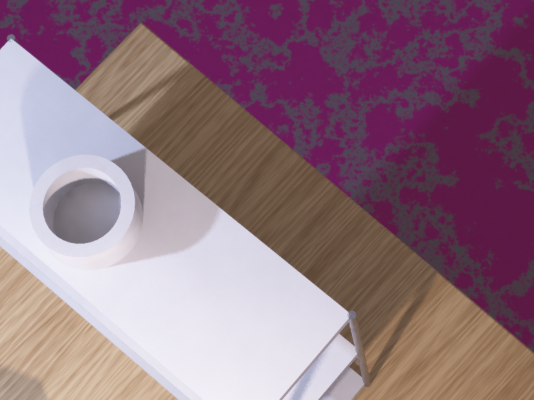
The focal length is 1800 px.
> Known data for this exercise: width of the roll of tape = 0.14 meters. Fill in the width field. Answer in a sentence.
It's 0.14 meters, as stated.
